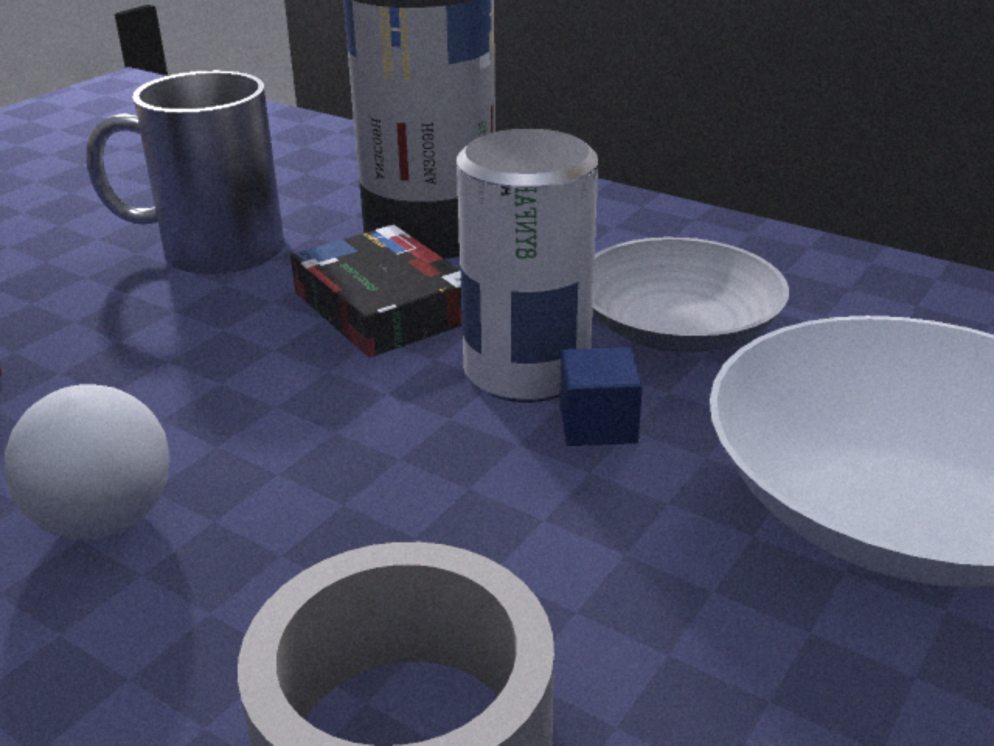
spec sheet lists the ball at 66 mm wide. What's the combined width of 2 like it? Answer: That would be 132 mm.
